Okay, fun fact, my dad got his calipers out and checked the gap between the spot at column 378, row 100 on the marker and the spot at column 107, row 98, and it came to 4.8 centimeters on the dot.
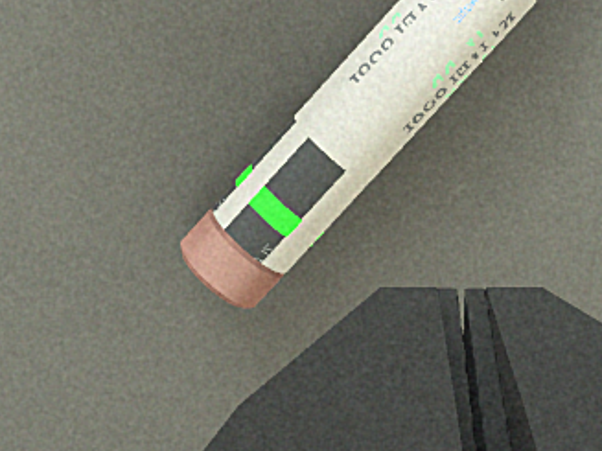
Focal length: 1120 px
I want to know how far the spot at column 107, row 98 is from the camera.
about 19.3 centimeters
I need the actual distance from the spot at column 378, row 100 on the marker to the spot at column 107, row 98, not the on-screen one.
4.8 centimeters
